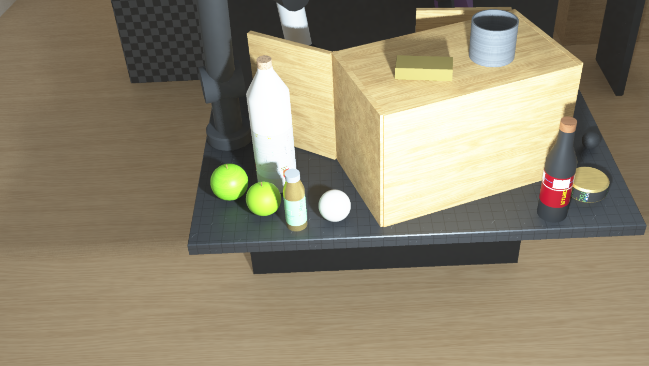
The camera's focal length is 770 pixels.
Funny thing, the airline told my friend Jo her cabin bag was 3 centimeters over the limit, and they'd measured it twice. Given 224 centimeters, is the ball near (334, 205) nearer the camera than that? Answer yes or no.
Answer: Yes.
